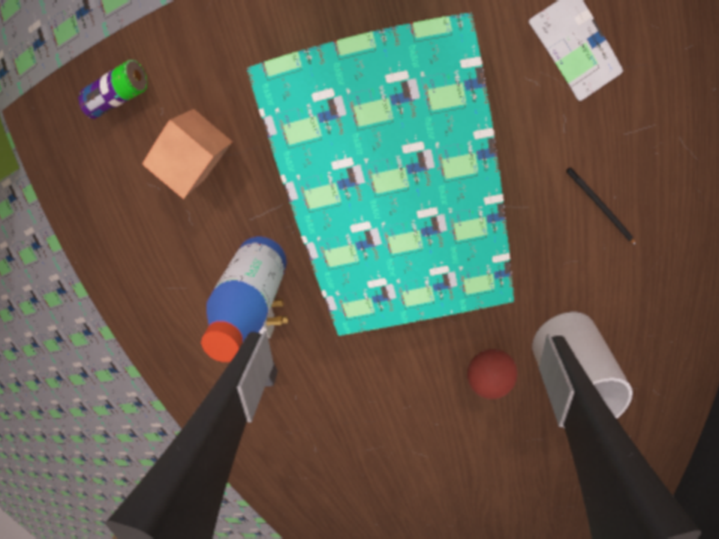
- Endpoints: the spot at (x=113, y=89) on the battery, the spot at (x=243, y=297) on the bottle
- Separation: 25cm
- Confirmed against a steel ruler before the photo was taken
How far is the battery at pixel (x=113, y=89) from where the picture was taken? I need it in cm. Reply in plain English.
36.2 cm.
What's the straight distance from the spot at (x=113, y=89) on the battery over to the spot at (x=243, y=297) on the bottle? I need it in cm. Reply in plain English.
It comes to 25 cm.
